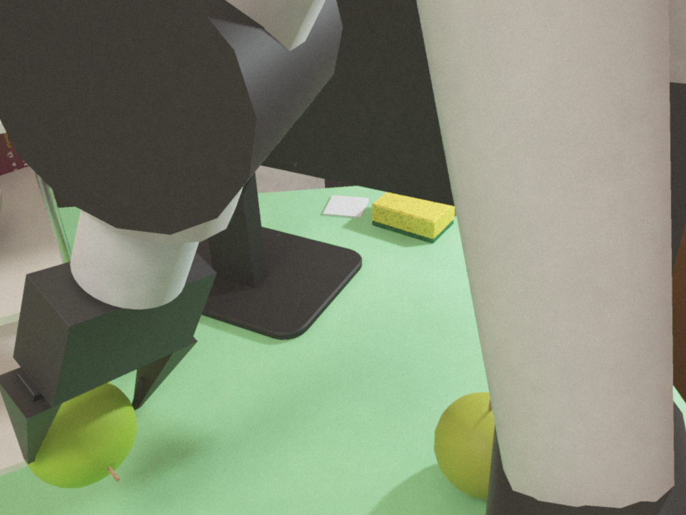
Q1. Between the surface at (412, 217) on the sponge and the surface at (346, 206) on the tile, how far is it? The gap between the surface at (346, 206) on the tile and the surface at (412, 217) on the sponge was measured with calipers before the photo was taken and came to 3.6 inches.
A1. 3.6 inches

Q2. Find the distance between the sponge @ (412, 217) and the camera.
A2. Around 26 inches

